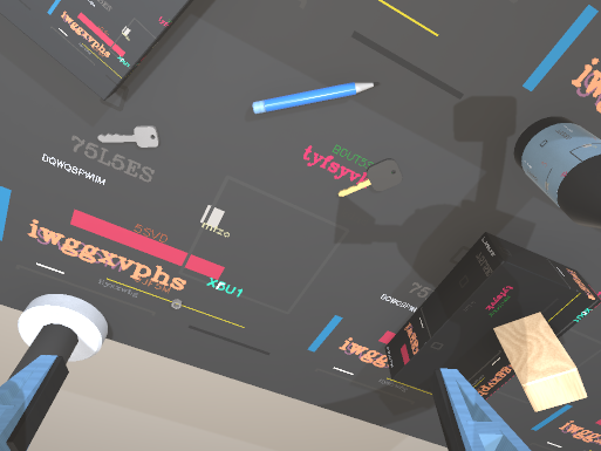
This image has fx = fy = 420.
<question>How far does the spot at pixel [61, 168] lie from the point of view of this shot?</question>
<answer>about 36.6cm</answer>
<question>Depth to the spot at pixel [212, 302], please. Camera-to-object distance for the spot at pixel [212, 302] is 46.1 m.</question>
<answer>That 46.1 m doesn't fit this picture. I'd estimate 46.1cm.</answer>
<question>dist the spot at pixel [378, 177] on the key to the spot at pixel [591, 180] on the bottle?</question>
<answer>about 15.4cm</answer>
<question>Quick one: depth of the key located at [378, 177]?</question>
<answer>about 37cm</answer>
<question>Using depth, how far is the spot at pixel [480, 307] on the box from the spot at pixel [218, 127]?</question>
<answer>about 29.4cm</answer>
